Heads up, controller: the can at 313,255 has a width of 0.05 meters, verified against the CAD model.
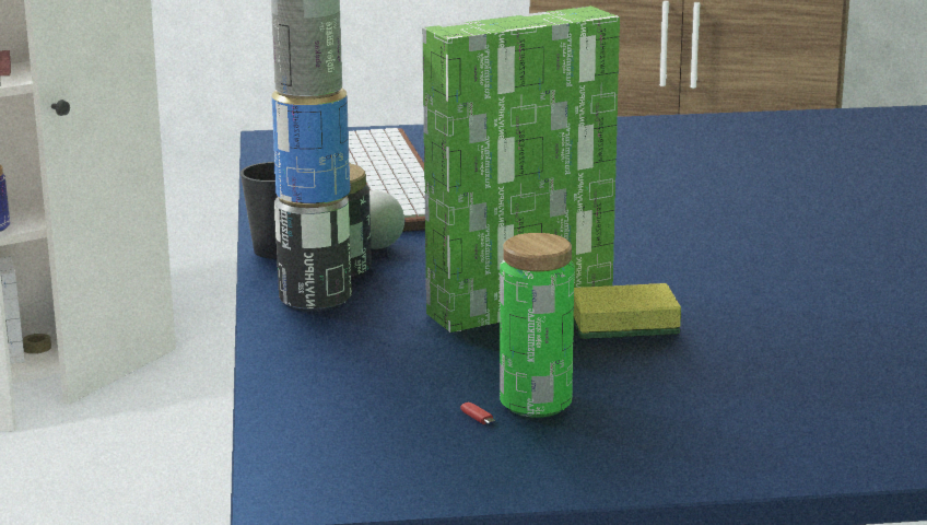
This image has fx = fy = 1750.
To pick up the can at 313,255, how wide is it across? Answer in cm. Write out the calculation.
Physical size: about 5.0 cm (your figure)
Answer: 5.0 cm
